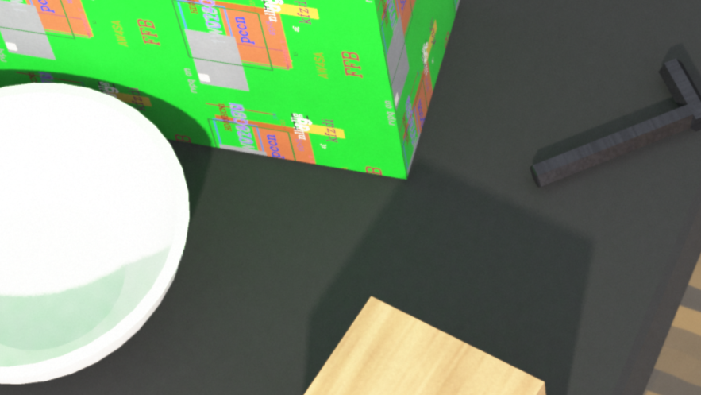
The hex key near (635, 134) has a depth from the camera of 63 centimetres.
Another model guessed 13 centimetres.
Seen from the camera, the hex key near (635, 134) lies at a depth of 63 centimetres.
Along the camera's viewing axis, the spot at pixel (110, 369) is 62 centimetres out.
